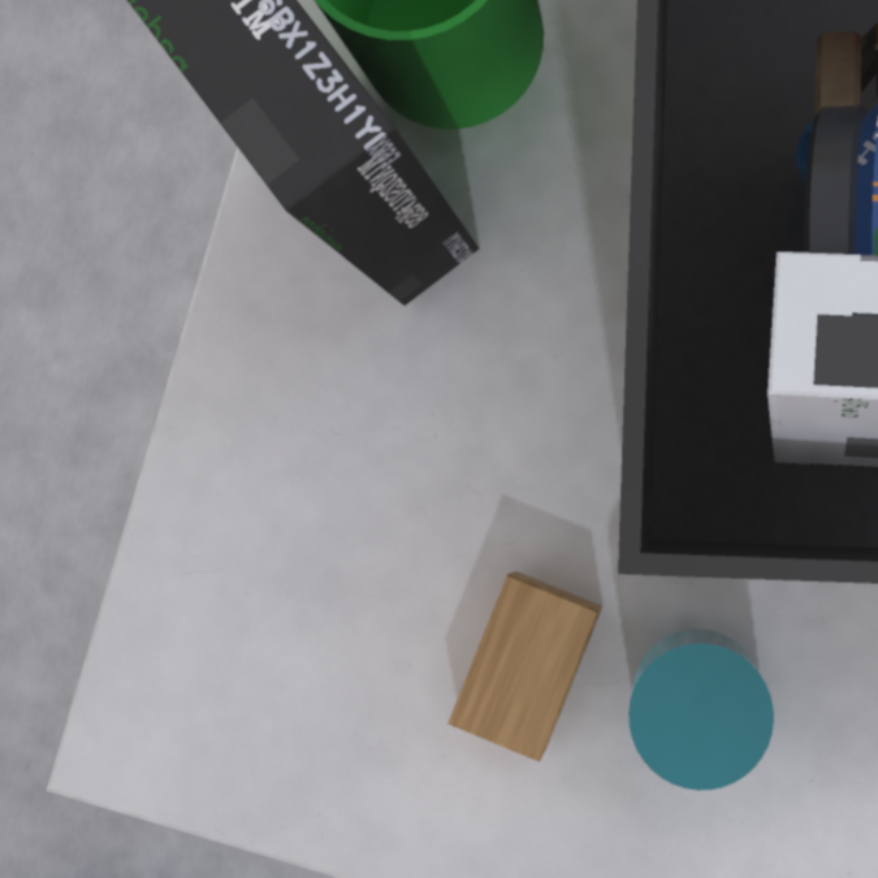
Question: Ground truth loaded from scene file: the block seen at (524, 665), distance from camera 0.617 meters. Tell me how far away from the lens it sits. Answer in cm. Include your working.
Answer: Distance ≈ 61.7 cm (as stated)
There's nothing to calculate: the depth is 61.7 cm.
